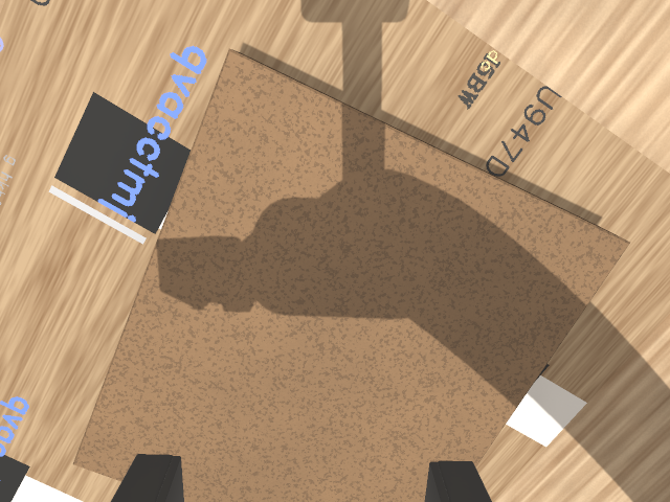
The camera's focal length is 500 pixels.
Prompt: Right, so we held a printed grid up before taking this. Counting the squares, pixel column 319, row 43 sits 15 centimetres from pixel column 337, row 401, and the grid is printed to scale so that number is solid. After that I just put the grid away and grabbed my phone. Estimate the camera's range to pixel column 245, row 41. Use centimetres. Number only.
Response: 20

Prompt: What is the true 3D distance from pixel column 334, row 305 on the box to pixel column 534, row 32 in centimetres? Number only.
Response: 13.5

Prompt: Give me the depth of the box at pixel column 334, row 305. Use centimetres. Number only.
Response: 20.6

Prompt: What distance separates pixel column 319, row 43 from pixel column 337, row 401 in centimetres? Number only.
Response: 15

